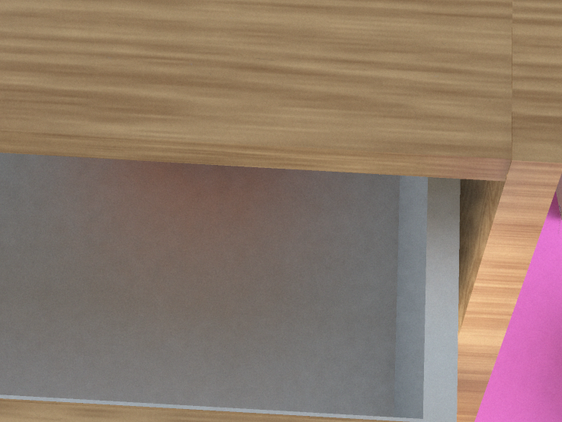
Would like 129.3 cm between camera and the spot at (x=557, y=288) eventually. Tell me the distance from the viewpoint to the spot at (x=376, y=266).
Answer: ~69.9 cm
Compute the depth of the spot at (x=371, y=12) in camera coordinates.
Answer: ~58.8 cm
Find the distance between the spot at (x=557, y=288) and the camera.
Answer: ~113.5 cm
